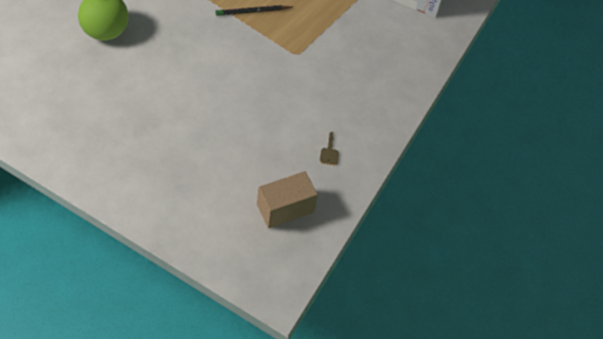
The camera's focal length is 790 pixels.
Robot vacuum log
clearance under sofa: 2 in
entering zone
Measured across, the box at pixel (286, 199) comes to 3.2 in.
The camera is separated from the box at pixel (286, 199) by 42.9 in.
